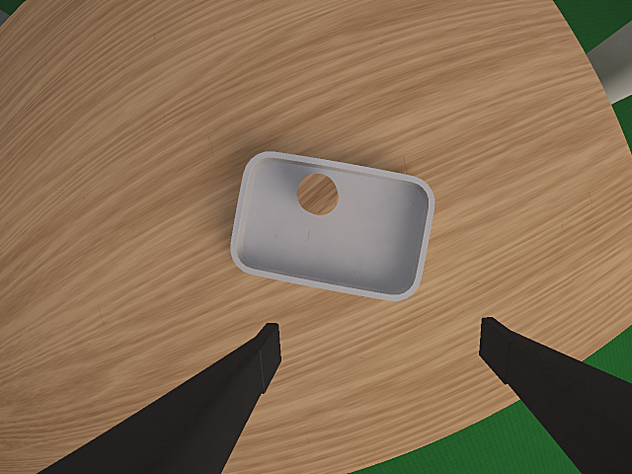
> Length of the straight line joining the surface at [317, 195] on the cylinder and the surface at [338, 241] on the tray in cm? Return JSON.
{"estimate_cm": 4.6}
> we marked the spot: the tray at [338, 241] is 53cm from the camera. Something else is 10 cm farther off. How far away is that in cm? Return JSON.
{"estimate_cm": 63}
